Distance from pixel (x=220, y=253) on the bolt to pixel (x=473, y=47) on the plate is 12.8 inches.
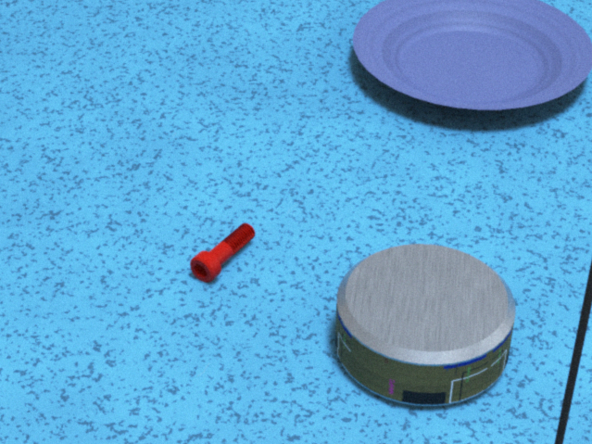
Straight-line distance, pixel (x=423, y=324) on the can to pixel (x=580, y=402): 4 inches.
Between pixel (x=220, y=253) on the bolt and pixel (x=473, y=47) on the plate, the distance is 12.8 inches.
